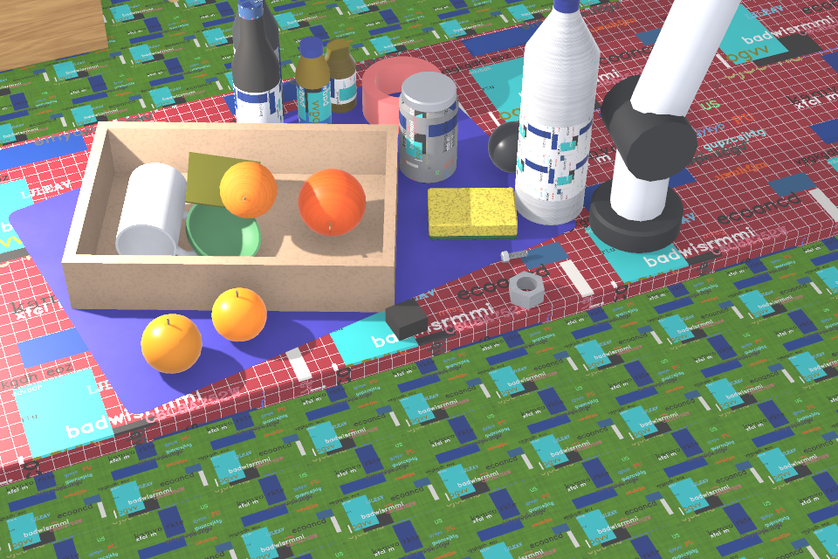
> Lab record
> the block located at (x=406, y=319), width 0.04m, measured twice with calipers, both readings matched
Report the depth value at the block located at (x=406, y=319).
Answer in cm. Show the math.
Real size = 4.0 cm (given)
Edge pixels: (389, 326), (423, 312)
Apparent size = sqrt((423 - 389)^2 + (326 - 312)^2) = 37 px
Focal length ≈ 1490 px
Depth = focal length * real size / apparent size = 1490 * 4.0 / 37 = 161.1 cm
